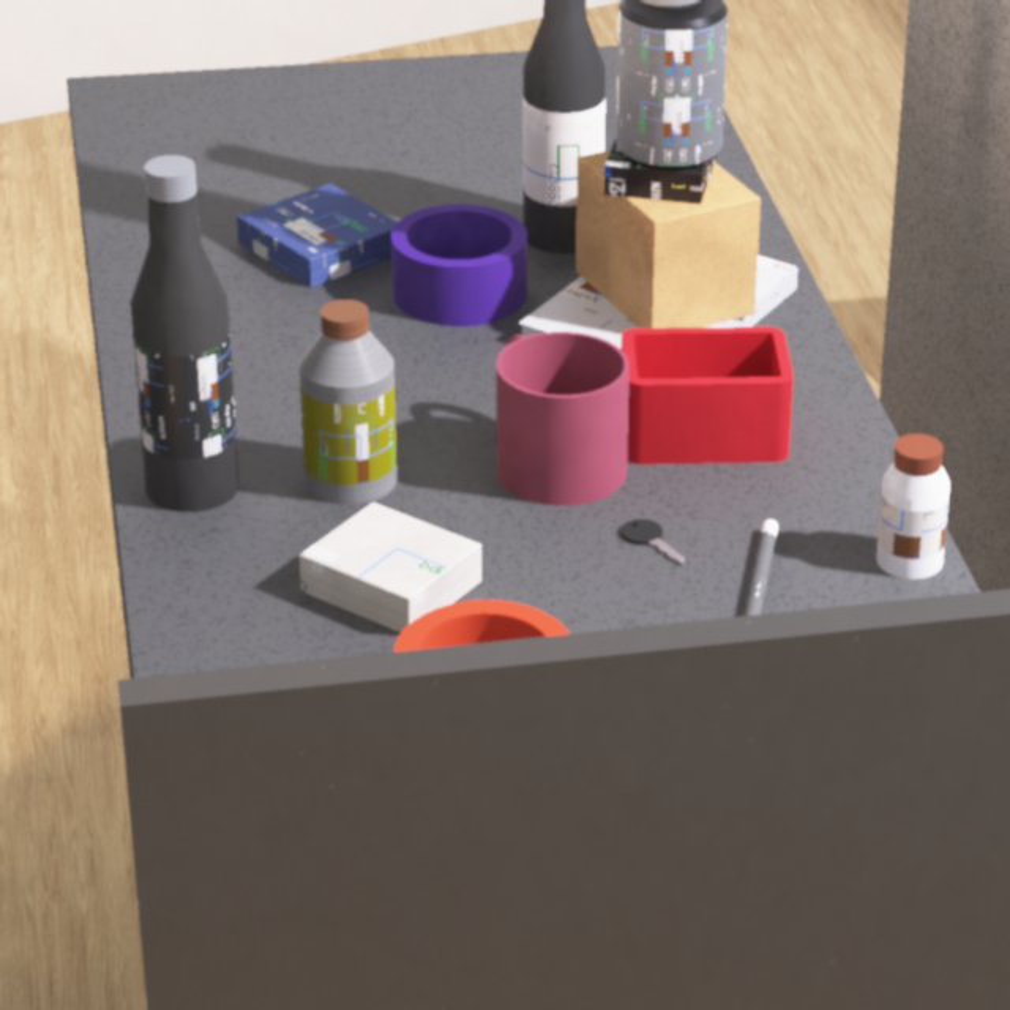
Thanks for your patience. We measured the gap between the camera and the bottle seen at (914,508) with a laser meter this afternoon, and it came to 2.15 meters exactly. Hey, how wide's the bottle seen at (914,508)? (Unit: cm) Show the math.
Distance from the camera ≈ 215.0 cm (given)
Edge pixels: (880, 503), (946, 509)
Span in pixels = √((946 − 880)² + (509 − 503)²) = 66 px
Focal length ≈ 2990 px
Real span = distance from the camera × span in pixels ÷ focal length = 215.0 × 66 ÷ 2990 = 4.7 cm
